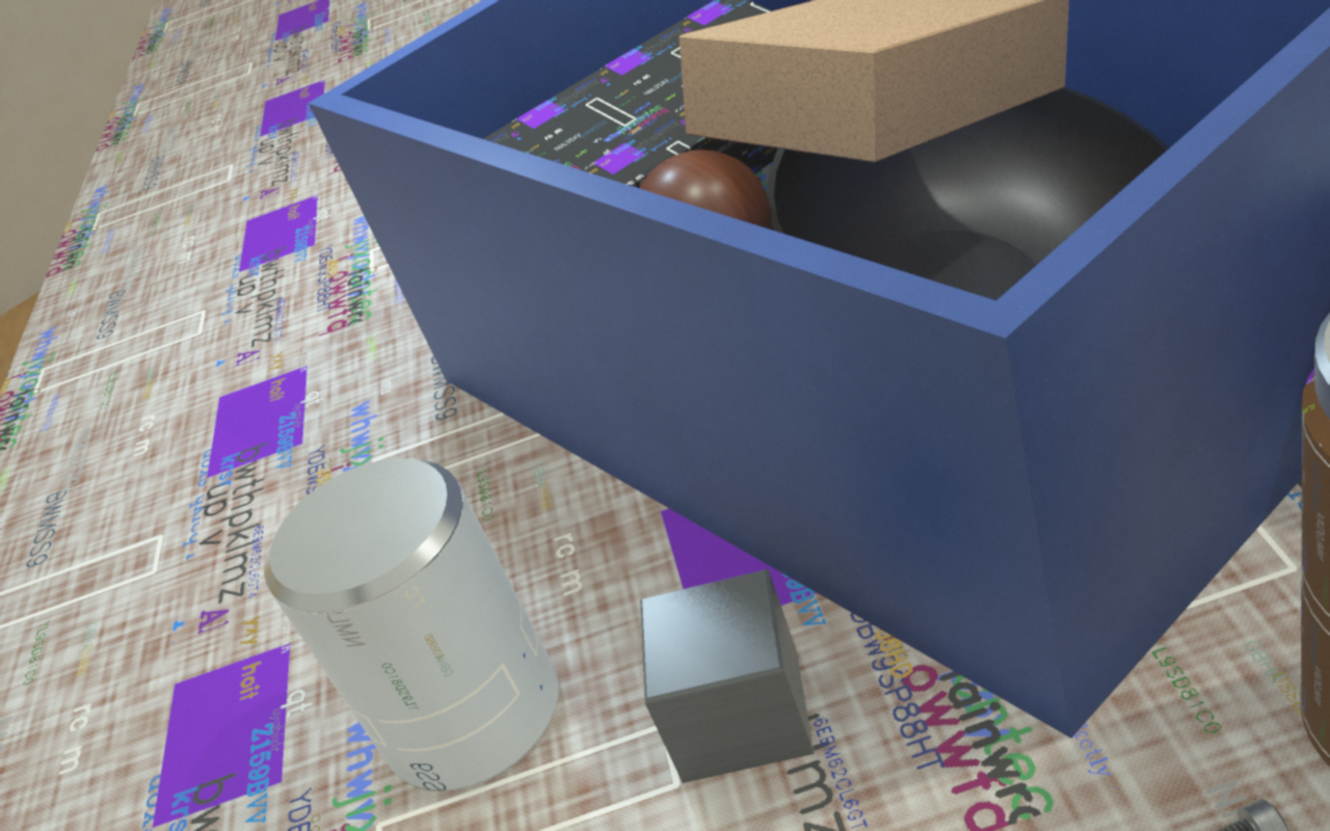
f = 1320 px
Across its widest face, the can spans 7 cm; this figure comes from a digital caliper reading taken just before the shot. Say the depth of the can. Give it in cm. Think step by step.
Actual size ≈ 7.0 cm (given)
Endpoints: (331, 682), (502, 568)
Apparent size = √((502 - 331)² + (682 - 568)²) = 206 px
Distance from the camera = focal length · actual size / apparent size = 1320 · 7.0 / 206 = 44.9 cm
